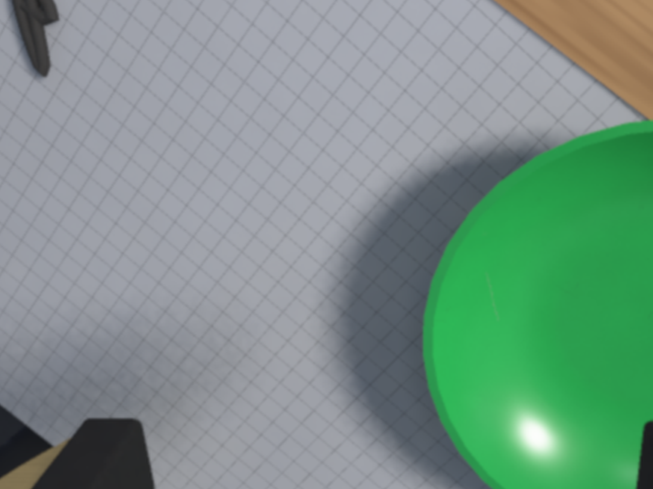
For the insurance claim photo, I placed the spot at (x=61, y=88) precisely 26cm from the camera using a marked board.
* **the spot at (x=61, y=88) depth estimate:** 26cm
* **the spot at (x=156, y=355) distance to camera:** 28.8cm
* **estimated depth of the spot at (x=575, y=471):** 22.9cm
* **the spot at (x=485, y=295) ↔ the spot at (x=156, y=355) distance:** 13.7cm
